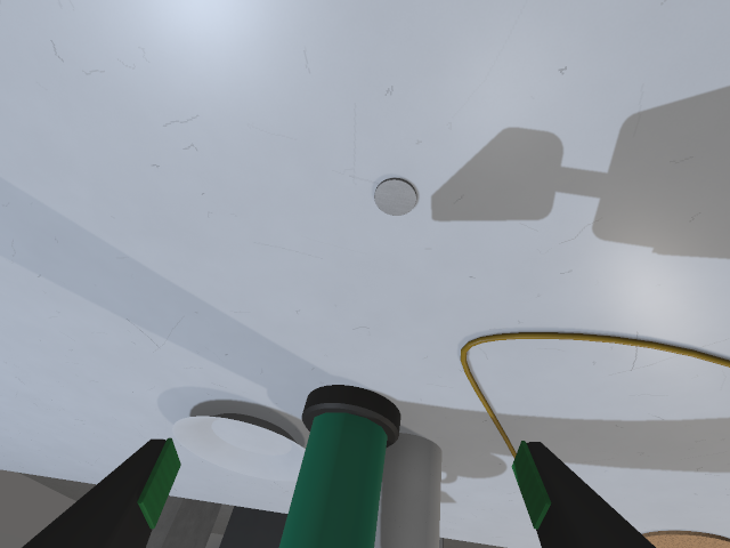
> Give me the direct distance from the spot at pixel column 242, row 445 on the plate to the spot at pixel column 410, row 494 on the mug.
23 cm or so.
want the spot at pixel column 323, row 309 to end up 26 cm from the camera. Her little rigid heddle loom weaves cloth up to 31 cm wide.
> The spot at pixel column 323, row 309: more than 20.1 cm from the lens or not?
yes
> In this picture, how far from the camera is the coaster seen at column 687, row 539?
Maybe 43.7 cm.
